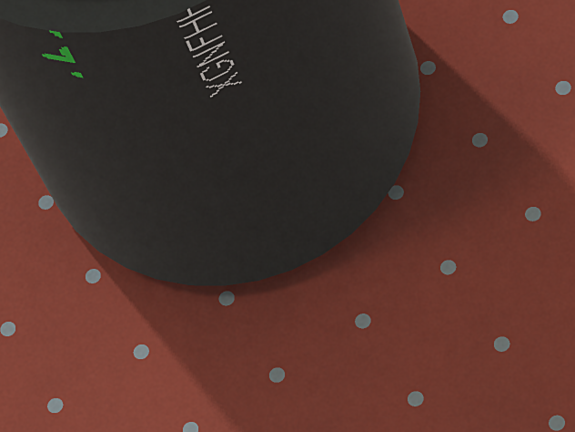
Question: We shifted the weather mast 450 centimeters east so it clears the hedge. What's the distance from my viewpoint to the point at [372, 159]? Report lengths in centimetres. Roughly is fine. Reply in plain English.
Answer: Approximately 54 centimeters.

